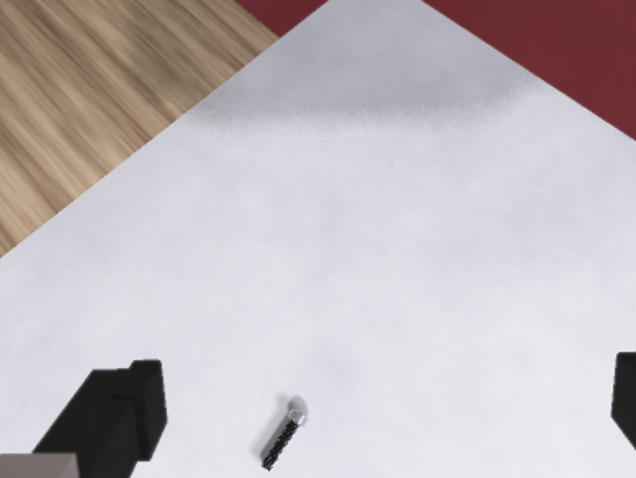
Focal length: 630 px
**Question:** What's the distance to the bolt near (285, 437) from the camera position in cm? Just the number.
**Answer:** 29.3

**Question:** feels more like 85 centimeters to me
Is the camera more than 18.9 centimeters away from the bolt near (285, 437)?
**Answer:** Yes

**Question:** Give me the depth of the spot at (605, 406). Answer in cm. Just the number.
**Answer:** 30.2

